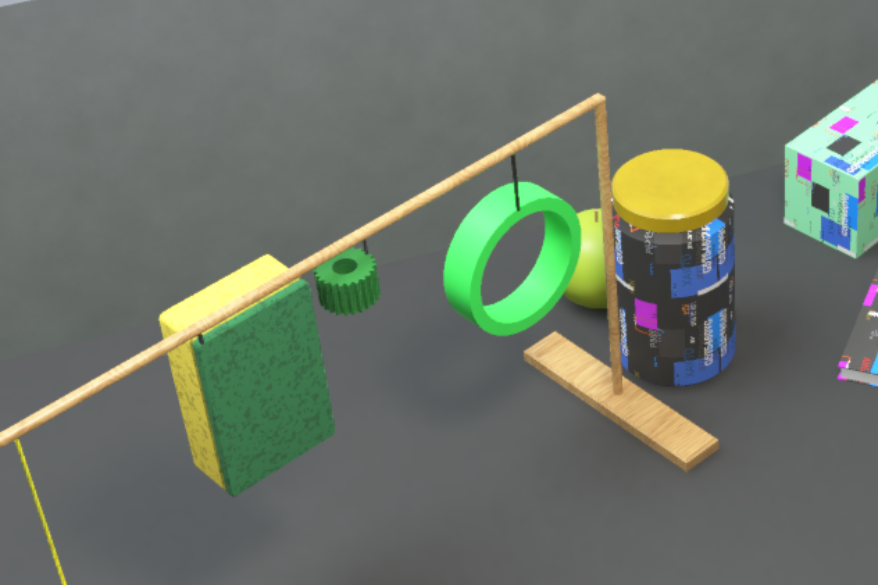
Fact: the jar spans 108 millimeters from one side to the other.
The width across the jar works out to 108 millimeters.
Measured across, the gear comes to 45 millimeters.
